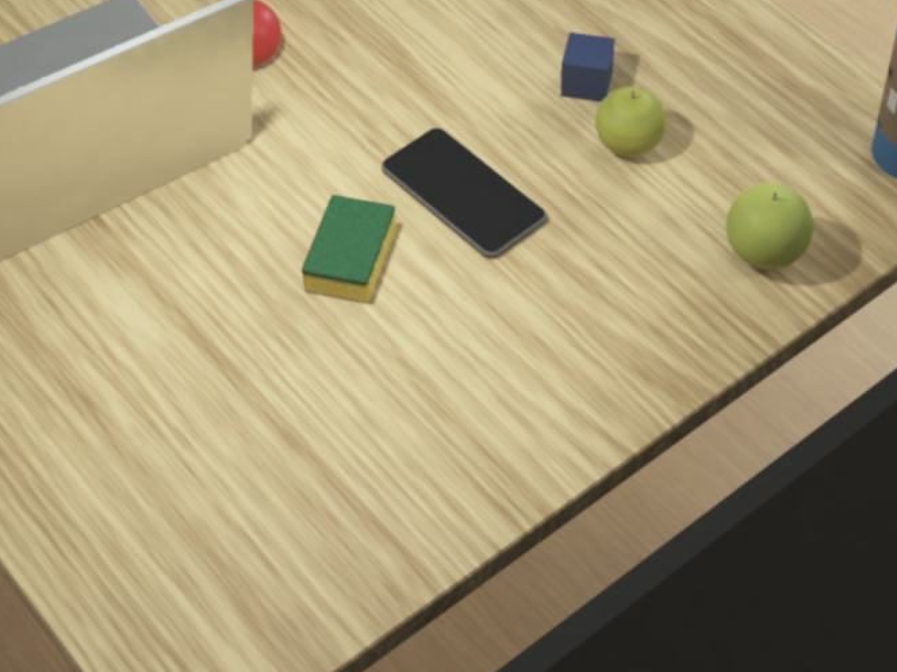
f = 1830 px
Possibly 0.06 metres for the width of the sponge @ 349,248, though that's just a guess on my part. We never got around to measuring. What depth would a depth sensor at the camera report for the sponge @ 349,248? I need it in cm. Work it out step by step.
True size ≈ 6.5 cm
Edge pixels: (315, 235), (383, 260)
Apparent size = √((383 − 315)² + (260 − 235)²) = 72 px
Distance = focal length × true size / apparent size = 1830 × 6.5 / 72 = 165.2 cm
